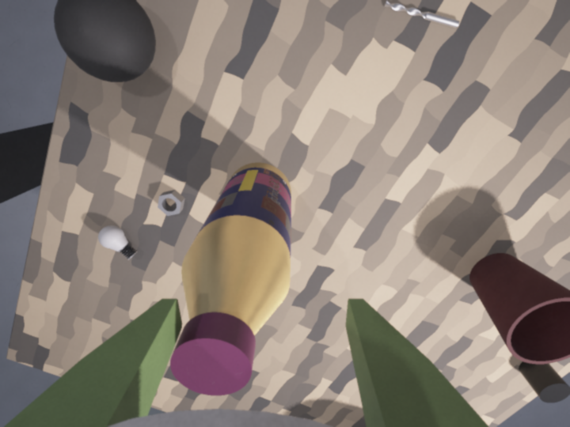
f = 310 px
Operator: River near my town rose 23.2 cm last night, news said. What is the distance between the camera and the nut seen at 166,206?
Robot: Depth: 27.8 cm.
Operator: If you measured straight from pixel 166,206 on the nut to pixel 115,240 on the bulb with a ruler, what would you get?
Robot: Looks like 5.5 cm.
